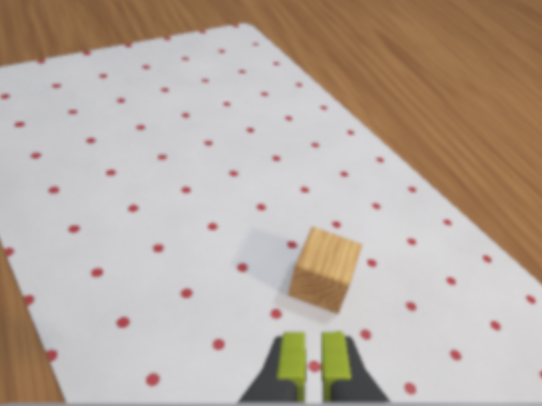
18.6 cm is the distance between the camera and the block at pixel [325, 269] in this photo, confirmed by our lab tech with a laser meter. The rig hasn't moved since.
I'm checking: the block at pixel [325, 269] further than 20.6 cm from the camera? no
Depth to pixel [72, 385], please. about 17 cm
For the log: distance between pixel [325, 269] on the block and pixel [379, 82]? about 17.5 cm
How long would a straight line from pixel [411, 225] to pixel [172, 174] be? about 11.4 cm
